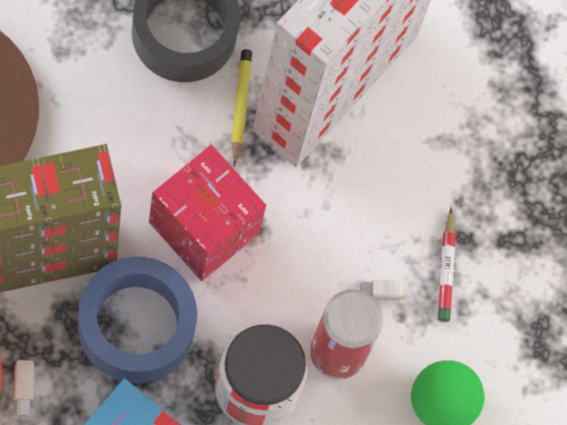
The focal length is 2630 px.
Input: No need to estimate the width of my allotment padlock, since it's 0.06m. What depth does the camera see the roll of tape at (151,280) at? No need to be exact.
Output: 2.4m.
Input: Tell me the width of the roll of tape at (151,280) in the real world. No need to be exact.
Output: 0.1m.
